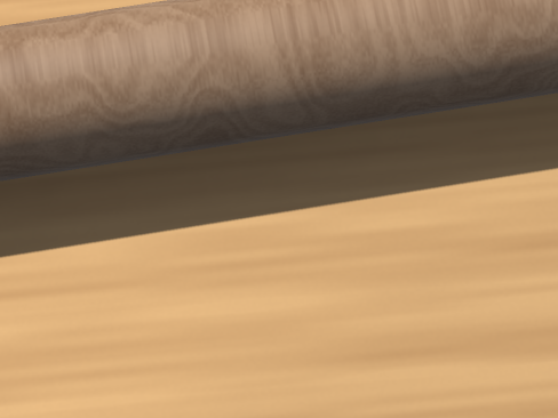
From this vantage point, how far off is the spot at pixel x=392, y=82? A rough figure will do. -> 40 cm.
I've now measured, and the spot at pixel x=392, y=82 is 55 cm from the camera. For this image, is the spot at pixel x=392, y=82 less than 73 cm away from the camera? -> Yes.
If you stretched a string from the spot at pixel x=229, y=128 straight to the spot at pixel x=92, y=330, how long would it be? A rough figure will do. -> 5 cm.
